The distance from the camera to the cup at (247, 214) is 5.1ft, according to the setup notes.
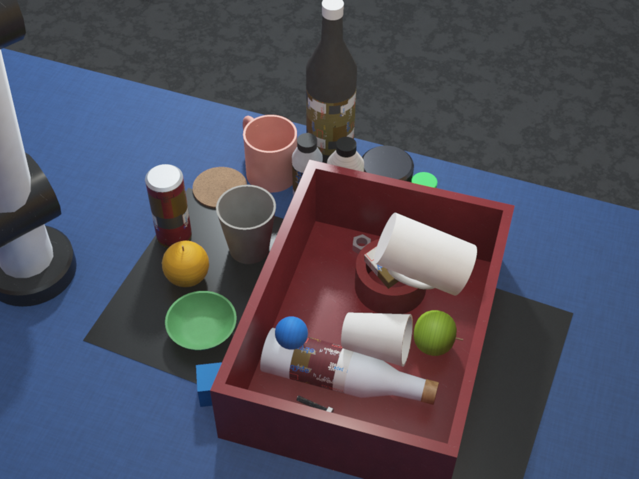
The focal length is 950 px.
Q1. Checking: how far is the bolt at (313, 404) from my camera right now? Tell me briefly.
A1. The depth is 4.5ft.

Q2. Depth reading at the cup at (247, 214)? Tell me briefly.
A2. It's 5.1ft away.

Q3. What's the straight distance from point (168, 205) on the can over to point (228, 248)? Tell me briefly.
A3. I get 0.5ft.

